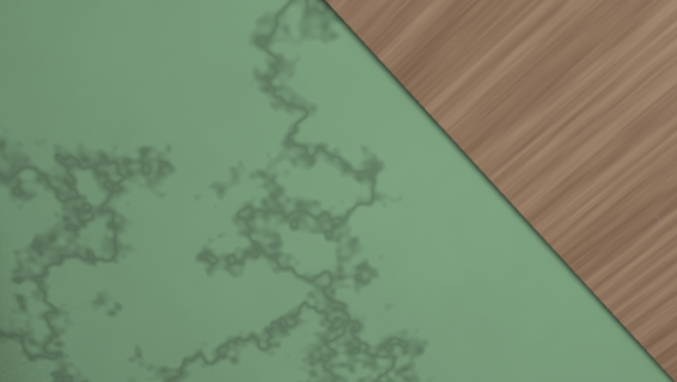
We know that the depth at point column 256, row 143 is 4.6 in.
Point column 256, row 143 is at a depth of 4.6 in.
